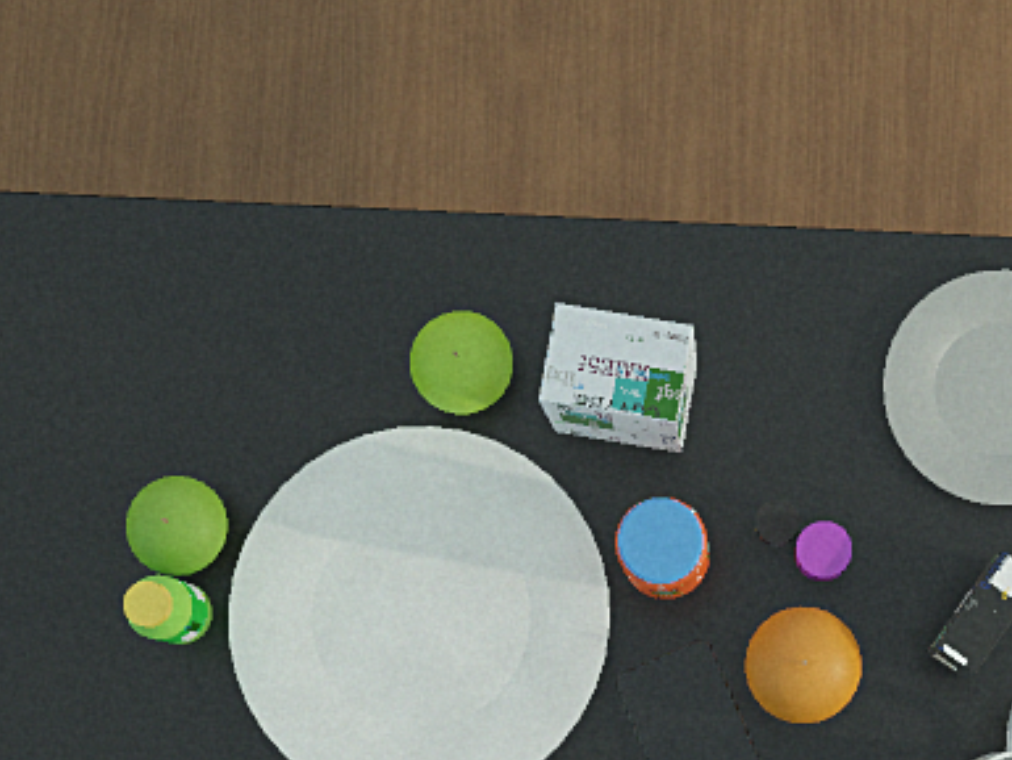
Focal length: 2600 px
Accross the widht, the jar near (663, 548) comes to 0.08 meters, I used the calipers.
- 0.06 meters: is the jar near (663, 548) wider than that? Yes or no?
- Yes.
